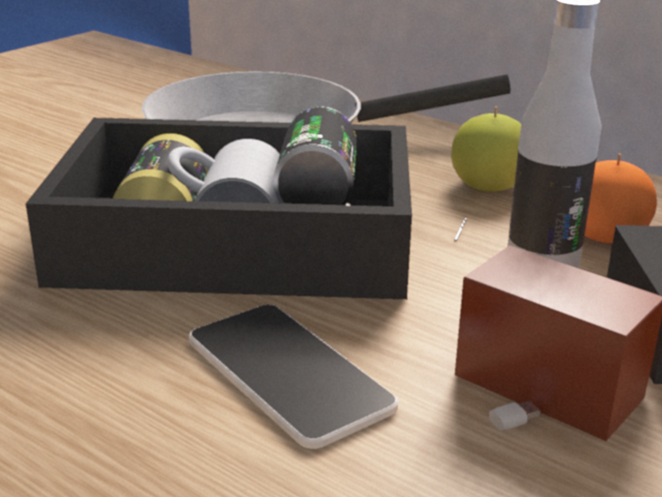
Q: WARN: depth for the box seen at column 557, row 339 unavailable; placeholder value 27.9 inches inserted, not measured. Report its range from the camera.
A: Approximately 23.5 inches.
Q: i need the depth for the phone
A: 25.6 inches, roughly.
